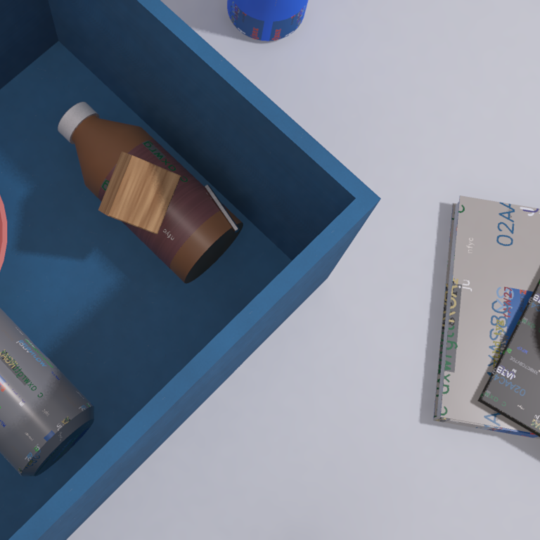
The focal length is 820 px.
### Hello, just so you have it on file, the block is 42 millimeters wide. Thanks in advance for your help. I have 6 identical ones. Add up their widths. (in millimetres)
252 millimeters.

